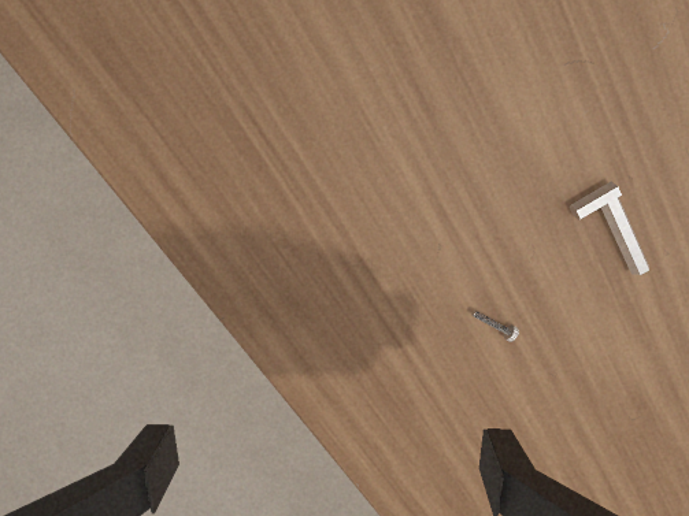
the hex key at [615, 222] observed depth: 18.2 cm.
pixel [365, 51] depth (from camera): 16.6 cm.
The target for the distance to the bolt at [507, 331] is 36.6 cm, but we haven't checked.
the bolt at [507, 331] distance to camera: 20 cm.
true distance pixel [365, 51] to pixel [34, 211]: 106.2 cm.
